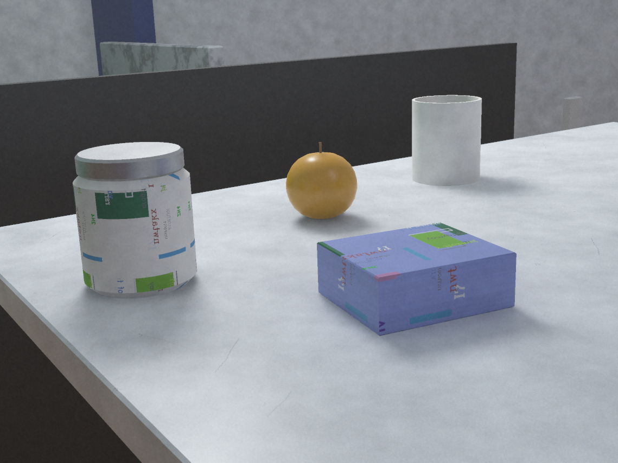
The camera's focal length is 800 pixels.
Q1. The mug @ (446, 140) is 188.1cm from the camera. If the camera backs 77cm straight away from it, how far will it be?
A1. 265.1cm

